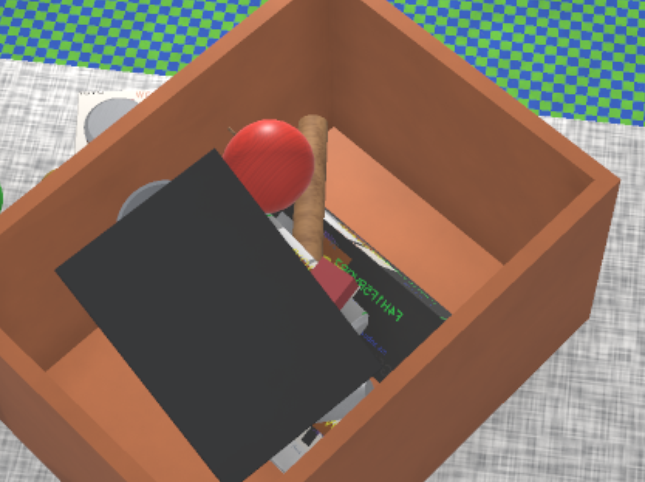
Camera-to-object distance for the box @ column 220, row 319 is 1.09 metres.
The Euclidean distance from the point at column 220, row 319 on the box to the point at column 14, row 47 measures 1.4 metres.
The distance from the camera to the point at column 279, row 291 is 1.097 metres.
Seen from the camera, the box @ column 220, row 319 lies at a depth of 1.09 metres.
